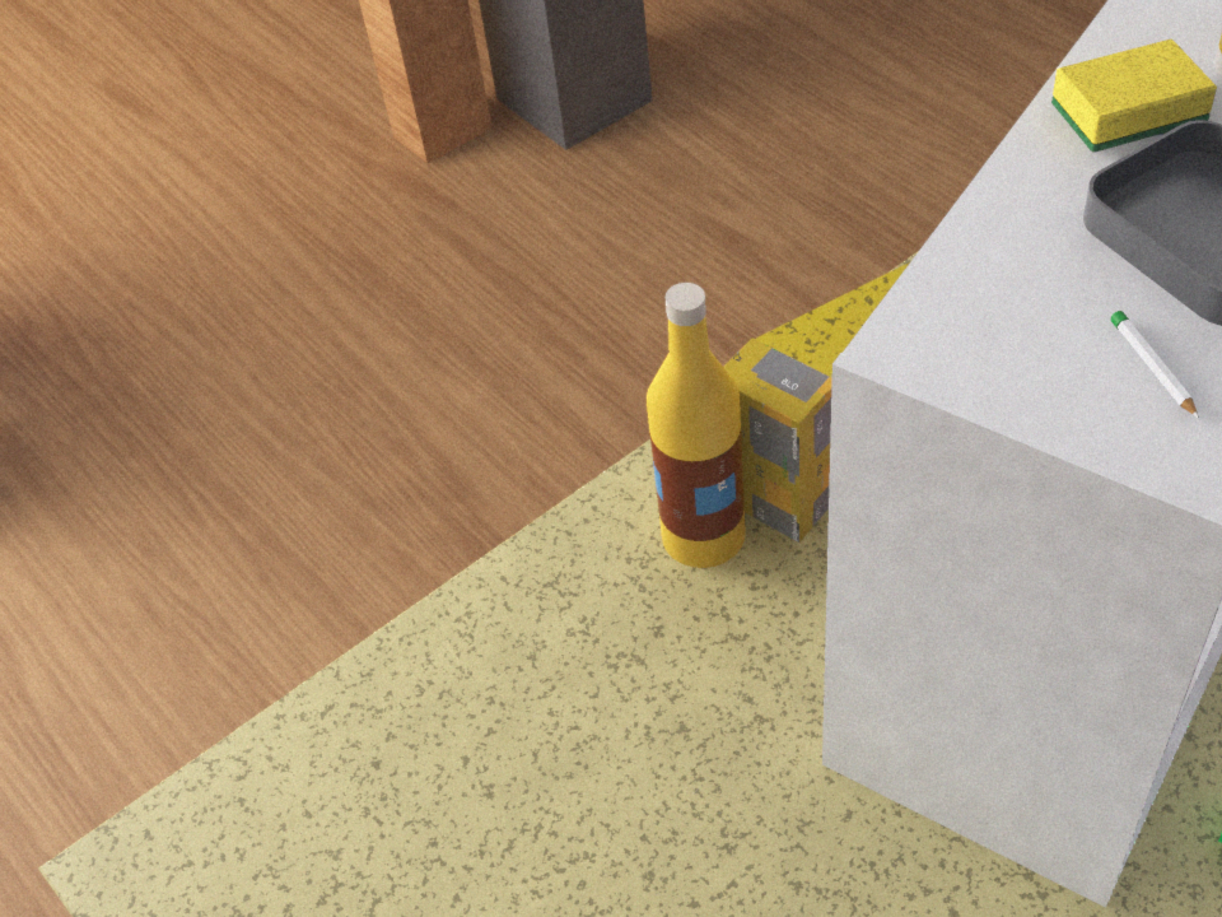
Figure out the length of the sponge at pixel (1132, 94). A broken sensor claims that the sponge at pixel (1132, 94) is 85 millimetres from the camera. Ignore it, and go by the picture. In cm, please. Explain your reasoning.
Distance from the camera ≈ 102.2 cm
Opposite edges: (1061, 114), (1205, 74)
Size in pixels = √((1205 − 1061)² + (114 − 74)²) = 149 px
Focal length ≈ 1550 px
Physical size = distance from the camera × size in pixels / focal length = 102.2 × 149 / 1550 = 9.8 cm
